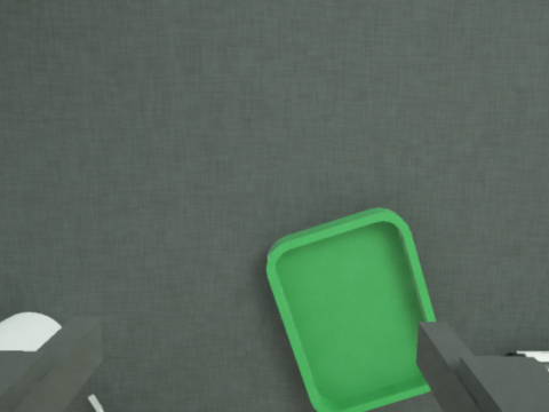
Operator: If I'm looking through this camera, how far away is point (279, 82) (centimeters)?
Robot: 28.2
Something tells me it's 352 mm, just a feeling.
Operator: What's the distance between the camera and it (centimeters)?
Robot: 28.2
